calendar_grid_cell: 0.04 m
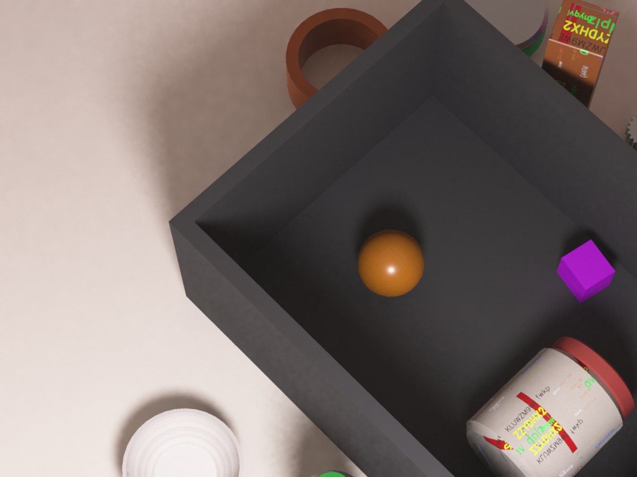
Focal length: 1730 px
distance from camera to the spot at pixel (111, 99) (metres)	1.56
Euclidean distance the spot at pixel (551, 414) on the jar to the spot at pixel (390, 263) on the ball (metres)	0.19
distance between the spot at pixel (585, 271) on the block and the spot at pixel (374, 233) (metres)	0.18
